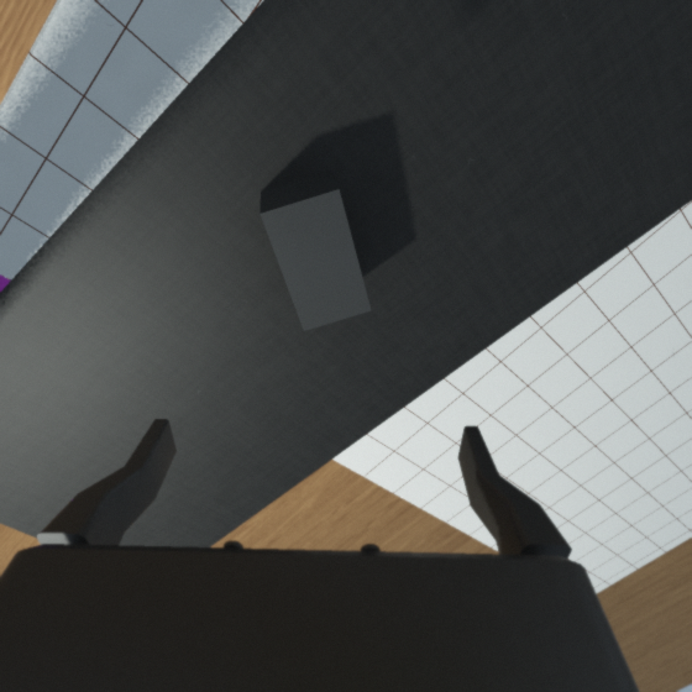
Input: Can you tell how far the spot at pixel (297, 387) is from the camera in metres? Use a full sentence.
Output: Measured from the camera, the spot at pixel (297, 387) is 0.397 metres away.
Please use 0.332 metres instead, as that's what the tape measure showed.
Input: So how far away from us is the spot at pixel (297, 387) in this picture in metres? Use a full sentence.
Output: The distance between the lens and the spot at pixel (297, 387) is 0.332 metres.
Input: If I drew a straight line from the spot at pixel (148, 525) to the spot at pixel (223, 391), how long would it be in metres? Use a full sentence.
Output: From the spot at pixel (148, 525) to the spot at pixel (223, 391) it is 0.154 metres.
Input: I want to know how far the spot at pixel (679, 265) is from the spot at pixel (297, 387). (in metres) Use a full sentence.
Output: Measured in 3D, the distance from the spot at pixel (679, 265) to the spot at pixel (297, 387) is 0.281 metres.
